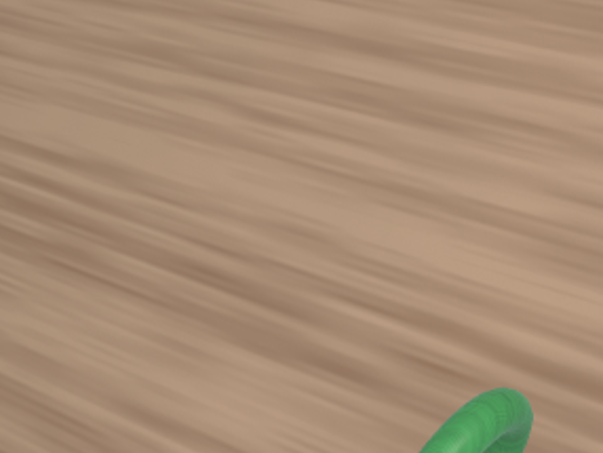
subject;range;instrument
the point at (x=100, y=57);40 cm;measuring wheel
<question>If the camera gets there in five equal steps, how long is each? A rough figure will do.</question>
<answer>8 cm</answer>
